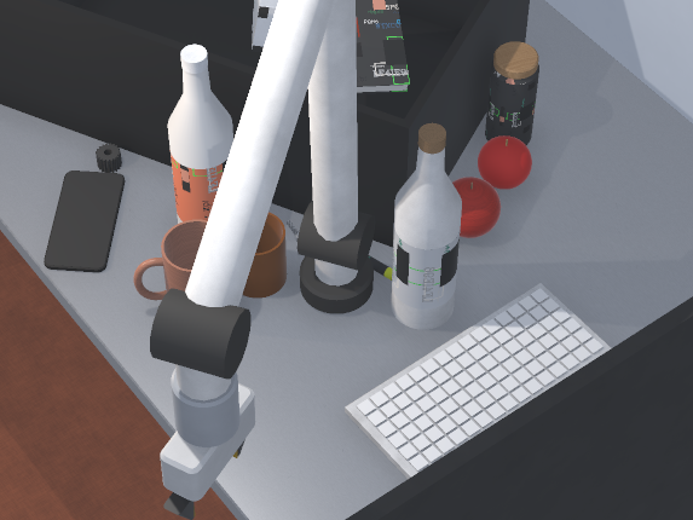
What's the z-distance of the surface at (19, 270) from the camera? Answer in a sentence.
The surface at (19, 270) sits about 11.1 feet away.
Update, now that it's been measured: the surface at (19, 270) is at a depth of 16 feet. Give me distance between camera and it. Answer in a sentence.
That's 16 feet.
